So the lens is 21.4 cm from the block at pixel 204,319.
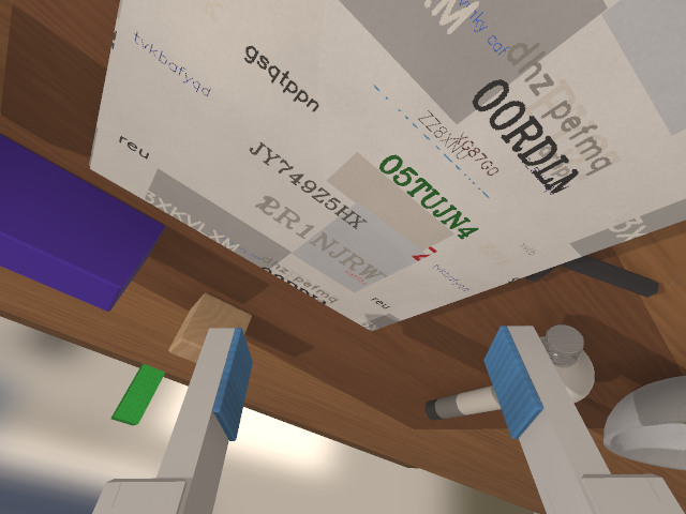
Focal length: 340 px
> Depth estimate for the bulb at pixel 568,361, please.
15.5 cm from the camera.
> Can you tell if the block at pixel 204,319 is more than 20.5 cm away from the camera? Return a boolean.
true
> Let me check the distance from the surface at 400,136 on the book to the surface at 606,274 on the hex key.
I get 10.1 cm.
